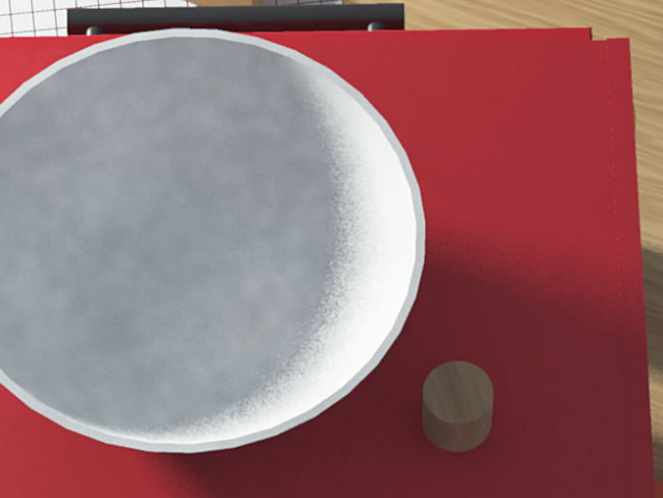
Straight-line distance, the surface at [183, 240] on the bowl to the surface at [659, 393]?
0.36 meters

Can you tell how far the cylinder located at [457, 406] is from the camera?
1.44 meters

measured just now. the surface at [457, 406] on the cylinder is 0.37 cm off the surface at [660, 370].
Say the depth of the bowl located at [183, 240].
1.49 meters

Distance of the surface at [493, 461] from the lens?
1.45 meters

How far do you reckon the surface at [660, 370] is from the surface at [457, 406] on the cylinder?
About 0.37 meters, going by the photo. Is 0.37 cm a typo?

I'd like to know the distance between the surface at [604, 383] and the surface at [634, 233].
0.06 meters

